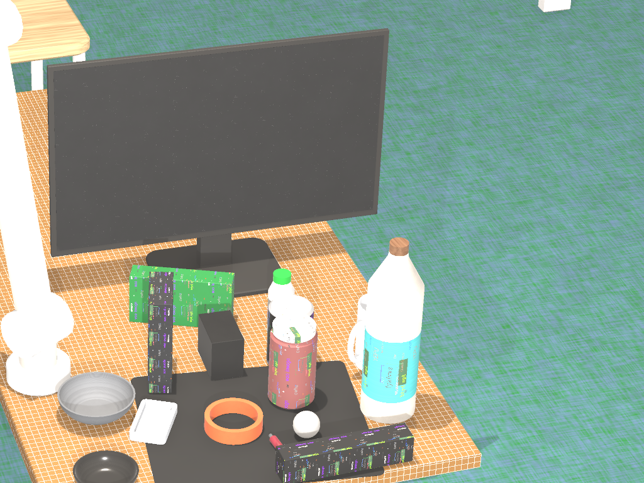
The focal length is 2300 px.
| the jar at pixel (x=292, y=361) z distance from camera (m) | 3.62 |
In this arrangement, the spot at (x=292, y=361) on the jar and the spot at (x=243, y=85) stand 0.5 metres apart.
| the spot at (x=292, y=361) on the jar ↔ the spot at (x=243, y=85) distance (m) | 0.5 |
